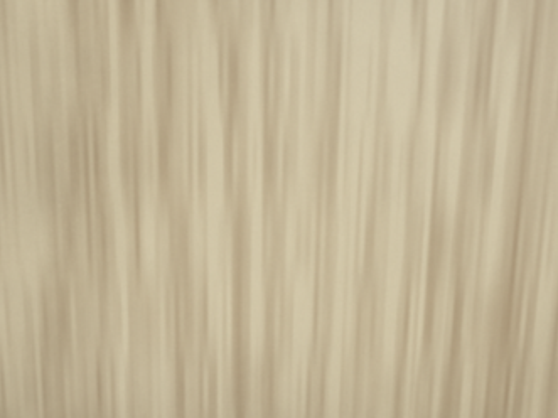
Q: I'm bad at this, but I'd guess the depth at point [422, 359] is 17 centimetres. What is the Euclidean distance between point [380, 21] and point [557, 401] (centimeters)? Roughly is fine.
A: 9 centimetres
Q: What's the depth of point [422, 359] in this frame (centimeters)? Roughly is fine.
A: 15 centimetres
